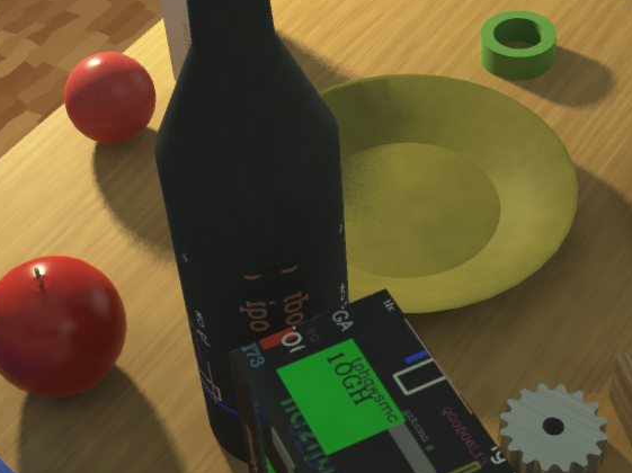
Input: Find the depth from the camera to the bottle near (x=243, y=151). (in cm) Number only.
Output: 48.1
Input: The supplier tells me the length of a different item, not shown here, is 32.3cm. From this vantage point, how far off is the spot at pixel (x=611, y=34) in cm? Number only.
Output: 84.2
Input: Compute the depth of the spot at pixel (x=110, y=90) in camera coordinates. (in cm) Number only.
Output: 75.6
